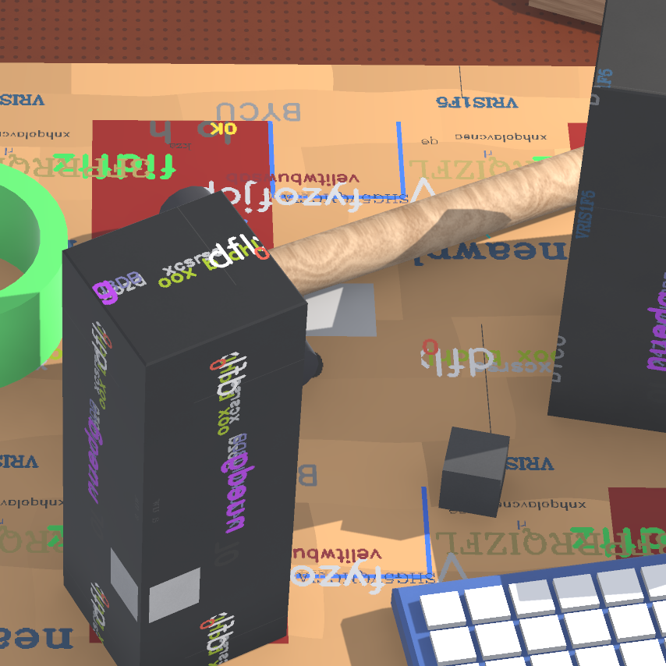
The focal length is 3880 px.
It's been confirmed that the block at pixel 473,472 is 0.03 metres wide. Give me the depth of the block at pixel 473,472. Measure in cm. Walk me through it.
Physical span ≈ 3.0 cm (your figure)
Endpoints: (443, 466), (503, 477)
Span in pixels = √((503 − 443)² + (477 − 466)²) = 61 px
Distance = focal length × physical span / span in pixels = 3880 × 3.0 / 61 = 190.8 cm
